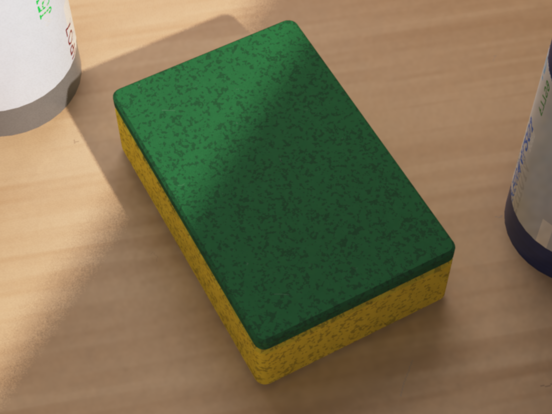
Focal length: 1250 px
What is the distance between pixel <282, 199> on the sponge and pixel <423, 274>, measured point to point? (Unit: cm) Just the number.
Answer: 5.1
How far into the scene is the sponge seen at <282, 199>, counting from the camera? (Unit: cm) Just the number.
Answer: 39.8
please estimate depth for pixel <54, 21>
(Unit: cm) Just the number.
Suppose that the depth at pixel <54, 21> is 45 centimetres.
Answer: 45
